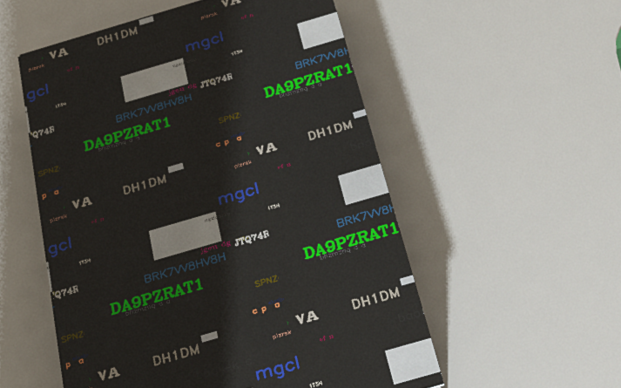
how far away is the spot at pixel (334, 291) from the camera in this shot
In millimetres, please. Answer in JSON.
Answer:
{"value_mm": 524}
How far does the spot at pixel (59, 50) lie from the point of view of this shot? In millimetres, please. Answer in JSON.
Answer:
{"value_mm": 601}
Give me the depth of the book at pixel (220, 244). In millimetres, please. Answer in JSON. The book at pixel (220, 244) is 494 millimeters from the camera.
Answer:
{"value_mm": 494}
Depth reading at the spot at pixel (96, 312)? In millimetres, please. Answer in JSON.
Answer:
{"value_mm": 490}
